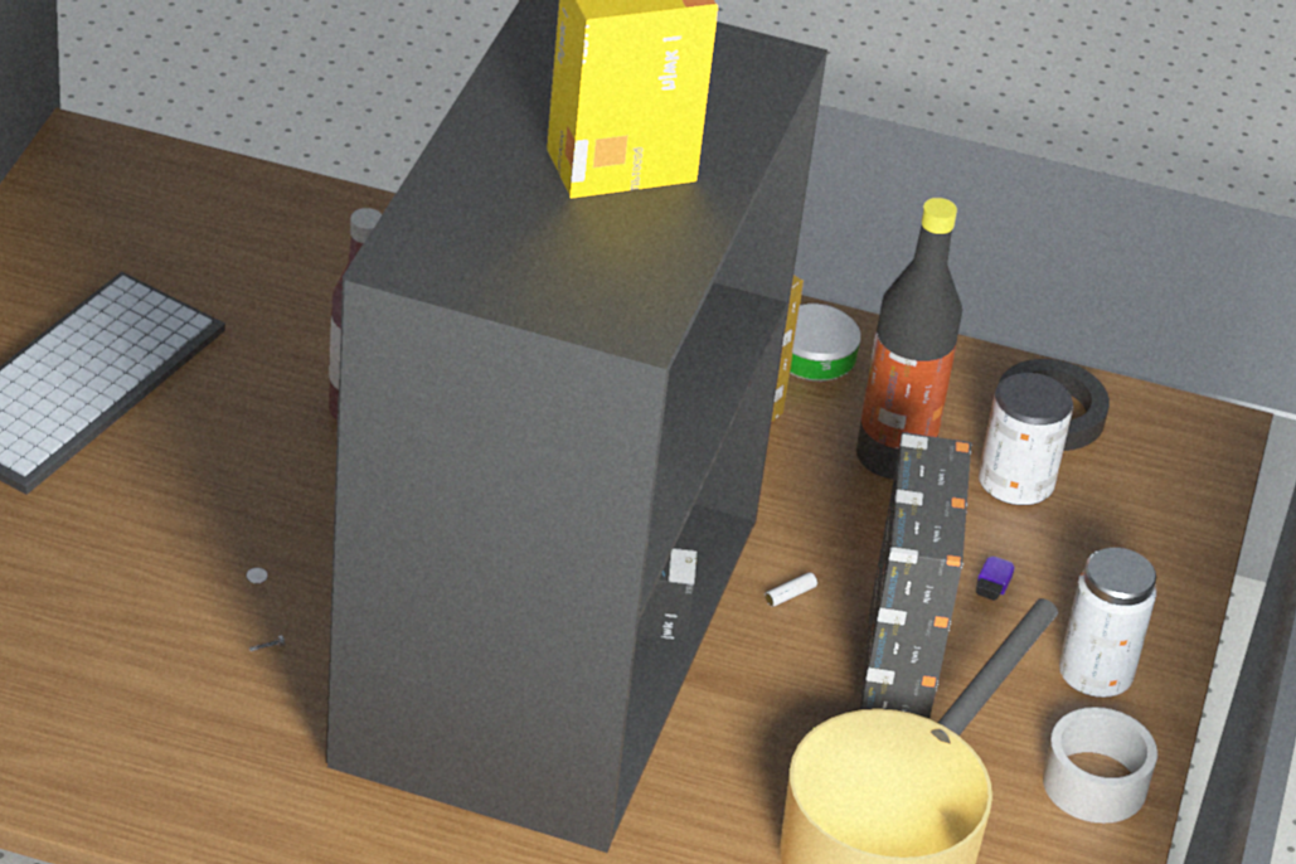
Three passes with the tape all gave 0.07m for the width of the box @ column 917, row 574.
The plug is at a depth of 3.19m.
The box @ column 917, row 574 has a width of 0.07m.
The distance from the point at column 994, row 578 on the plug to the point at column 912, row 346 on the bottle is 0.23m.
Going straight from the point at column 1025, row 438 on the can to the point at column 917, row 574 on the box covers 0.36m.
